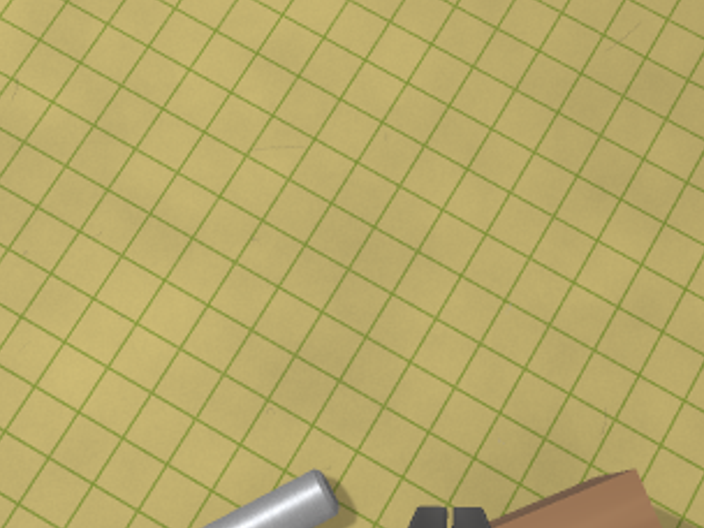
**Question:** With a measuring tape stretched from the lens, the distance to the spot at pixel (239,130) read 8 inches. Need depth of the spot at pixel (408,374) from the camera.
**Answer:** roughly 7 inches

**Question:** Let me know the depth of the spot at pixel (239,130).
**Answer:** 8 inches

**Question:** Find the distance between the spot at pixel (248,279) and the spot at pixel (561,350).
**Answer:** roughly 3 inches

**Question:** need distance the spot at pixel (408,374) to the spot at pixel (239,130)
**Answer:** roughly 3 inches

